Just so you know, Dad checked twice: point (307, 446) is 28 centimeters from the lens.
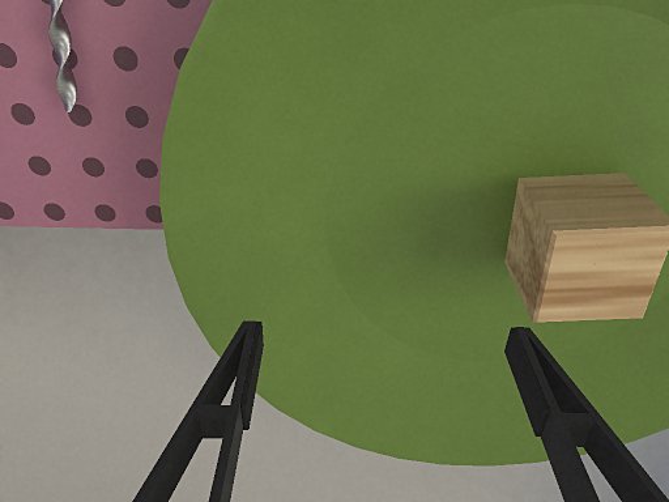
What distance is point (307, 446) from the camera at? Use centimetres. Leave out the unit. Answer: 28
